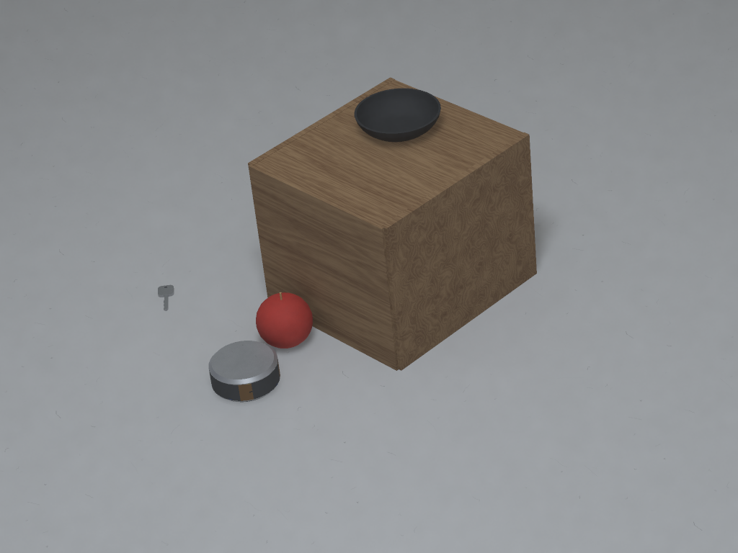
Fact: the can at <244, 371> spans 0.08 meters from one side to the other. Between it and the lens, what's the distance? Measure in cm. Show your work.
True size ≈ 8.0 cm (given)
Edge pixels: (210, 376), (278, 365)
Size in the image = √((278 − 210)² + (376 − 365)²) = 69 px
Focal length ≈ 2080 px
Depth = focal length × true size / size in the image = 2080 × 8.0 / 69 = 241.2 cm
